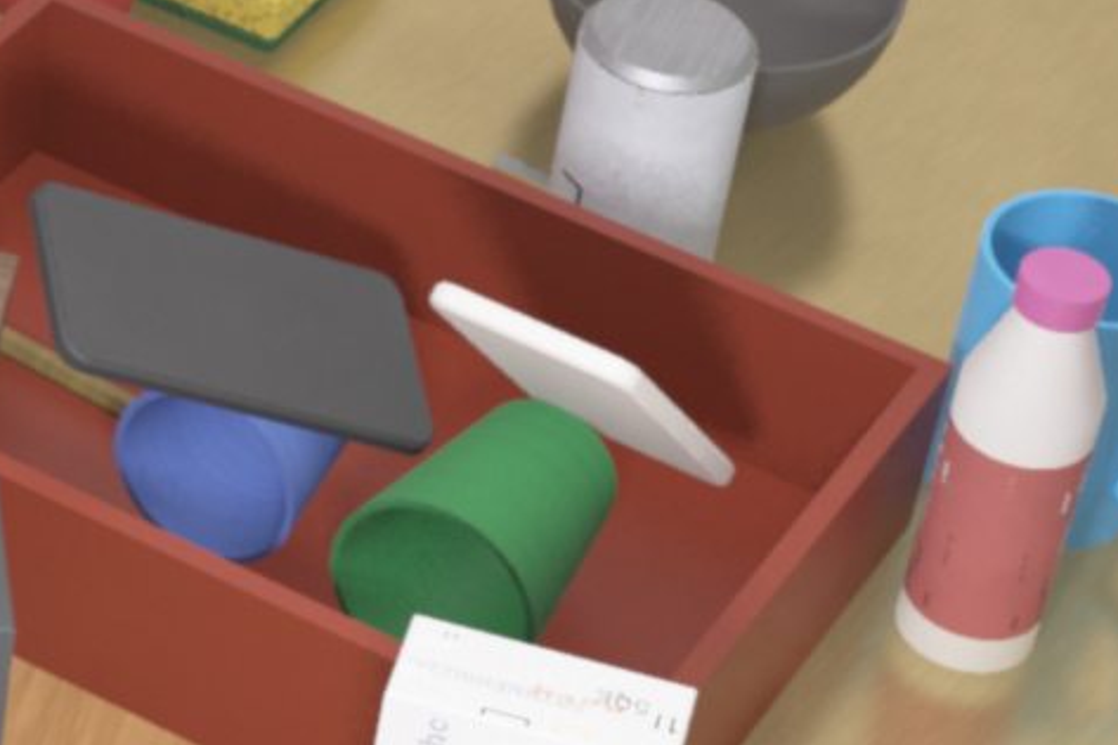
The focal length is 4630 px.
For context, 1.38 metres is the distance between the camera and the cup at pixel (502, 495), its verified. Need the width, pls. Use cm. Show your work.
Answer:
Depth ≈ 138.0 cm (your figure)
Endpoints: (399, 480), (572, 577)
Span in pixels = √((572 − 399)² + (577 − 480)²) = 198 px
Actual span = depth × span in pixels / focal length = 138.0 × 198 / 4630 = 5.9 cm
